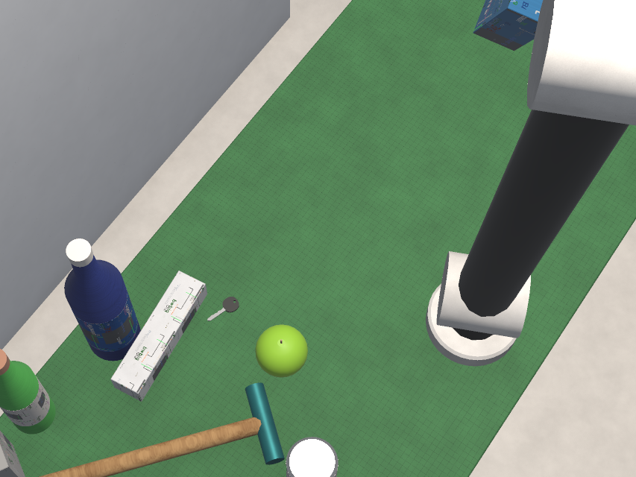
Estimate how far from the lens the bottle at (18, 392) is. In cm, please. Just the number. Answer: 143
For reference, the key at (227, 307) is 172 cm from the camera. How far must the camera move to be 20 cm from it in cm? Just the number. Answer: 152
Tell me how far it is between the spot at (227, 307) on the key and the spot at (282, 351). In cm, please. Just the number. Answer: 14
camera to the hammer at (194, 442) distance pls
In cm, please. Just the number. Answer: 161
